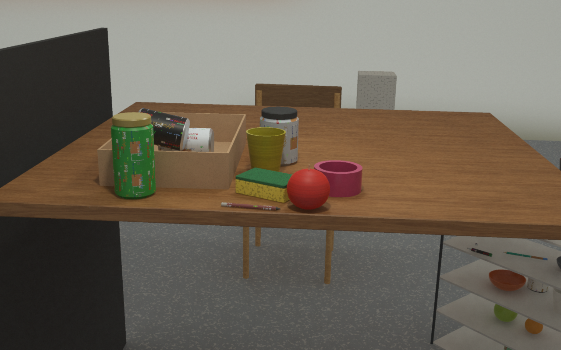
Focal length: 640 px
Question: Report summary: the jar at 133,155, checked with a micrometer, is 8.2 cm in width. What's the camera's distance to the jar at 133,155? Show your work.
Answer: Physical size ~ 8.2 cm (your figure)
Edge pixels: (113, 156), (154, 154)
Size in pixels = sqrt((154 - 113)**2 + (156 - 154)**2) = 41 px
Depth = focal length * physical size / size in pixels = 640 * 8.2 / 41 = 128.0 cm
